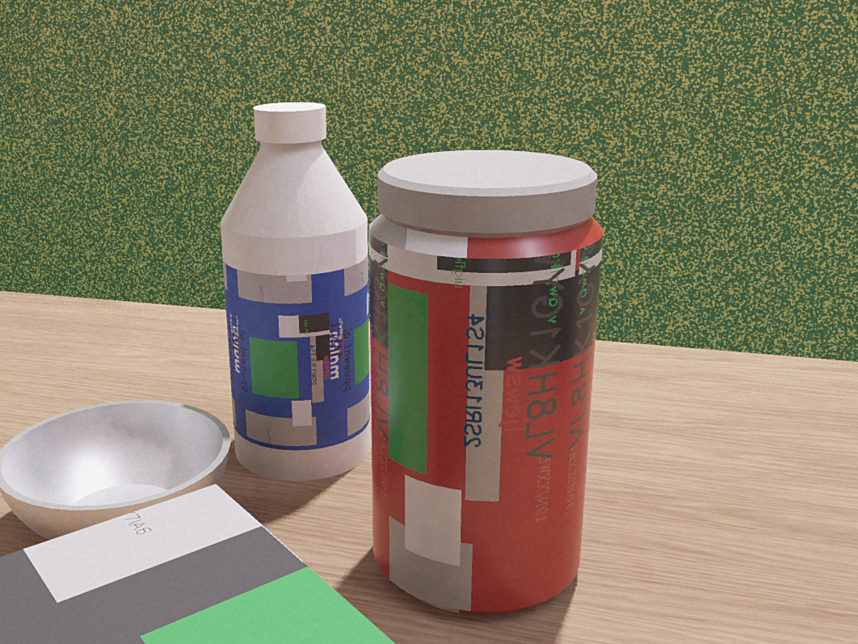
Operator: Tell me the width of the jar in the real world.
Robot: 2.9 inches.
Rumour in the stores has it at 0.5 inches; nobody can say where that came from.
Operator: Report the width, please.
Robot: 2.9 inches.
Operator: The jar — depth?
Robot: 11.1 inches.
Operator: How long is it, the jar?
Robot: 6.2 inches.
